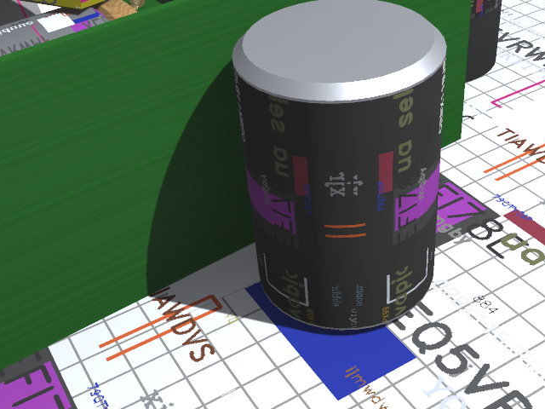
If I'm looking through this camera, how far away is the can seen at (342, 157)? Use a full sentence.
The z-distance from the camera to the can seen at (342, 157) is 25.1 centimetres.

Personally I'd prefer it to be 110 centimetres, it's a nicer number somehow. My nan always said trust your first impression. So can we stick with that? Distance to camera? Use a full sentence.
The camera is separated from the can seen at (342, 157) by 25.1 centimetres.

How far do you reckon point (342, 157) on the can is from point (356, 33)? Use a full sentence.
The Euclidean distance from point (342, 157) on the can to point (356, 33) measures 4.6 centimetres.

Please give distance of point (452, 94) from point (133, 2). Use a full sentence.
The segment joining point (452, 94) and point (133, 2) has a length of 27.6 centimetres.

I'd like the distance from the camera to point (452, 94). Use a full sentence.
The distance between the lens and point (452, 94) is 38.5 centimetres.

